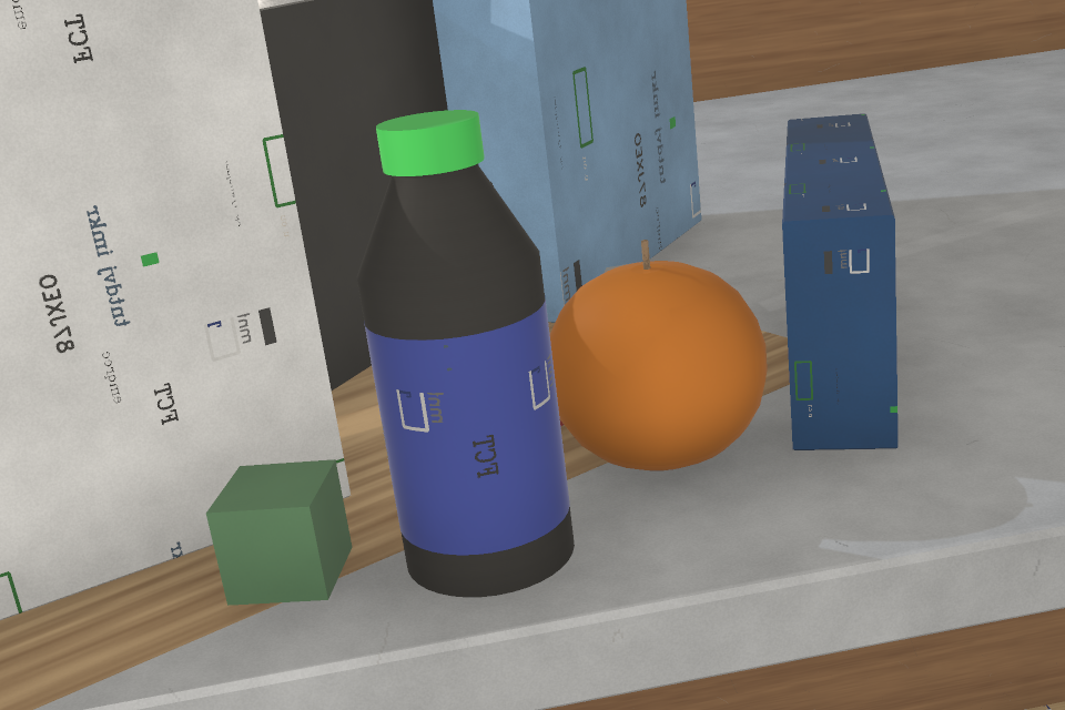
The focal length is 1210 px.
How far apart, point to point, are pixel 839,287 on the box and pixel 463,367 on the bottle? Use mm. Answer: approximately 147 mm
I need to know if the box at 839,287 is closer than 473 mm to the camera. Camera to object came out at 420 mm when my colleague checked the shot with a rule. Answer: yes
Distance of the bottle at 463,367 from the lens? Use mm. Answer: approximately 349 mm
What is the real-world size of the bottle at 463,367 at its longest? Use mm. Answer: approximately 147 mm
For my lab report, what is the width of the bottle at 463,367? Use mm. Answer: approximately 53 mm
